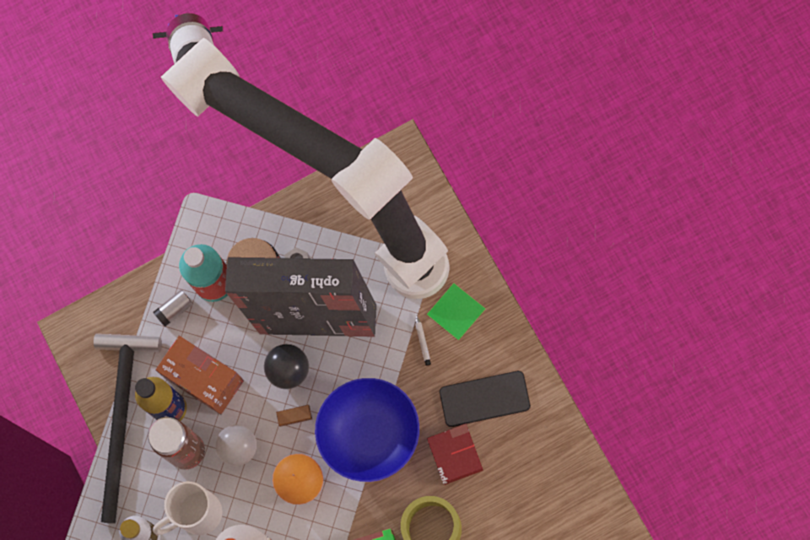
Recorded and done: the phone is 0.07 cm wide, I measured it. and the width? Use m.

That 0.07 cm doesn't fit this picture. I'd estimate 0.07 meters.

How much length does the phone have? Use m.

About 0.14 meters.

